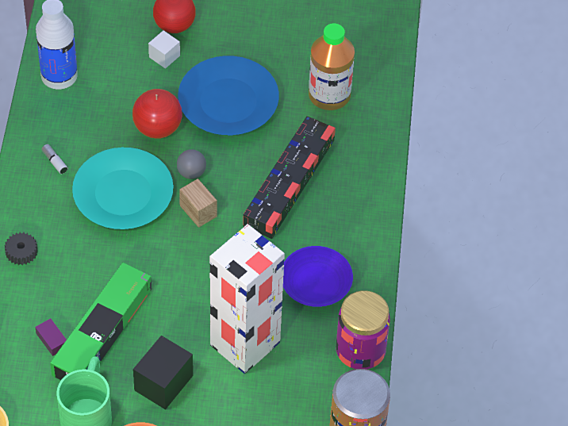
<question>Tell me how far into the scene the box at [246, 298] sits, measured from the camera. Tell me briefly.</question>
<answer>8.6 feet, roughly.</answer>
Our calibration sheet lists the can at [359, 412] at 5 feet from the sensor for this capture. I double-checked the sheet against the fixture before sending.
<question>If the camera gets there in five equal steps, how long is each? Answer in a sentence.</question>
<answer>That would be 1 foot.</answer>
